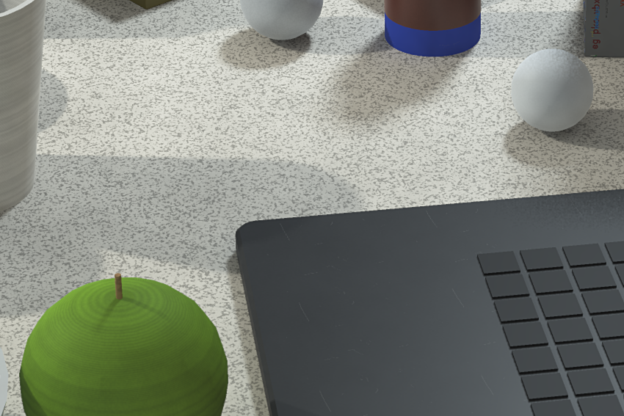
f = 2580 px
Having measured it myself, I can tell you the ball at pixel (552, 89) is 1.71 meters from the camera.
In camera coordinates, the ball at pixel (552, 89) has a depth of 1.71 meters.
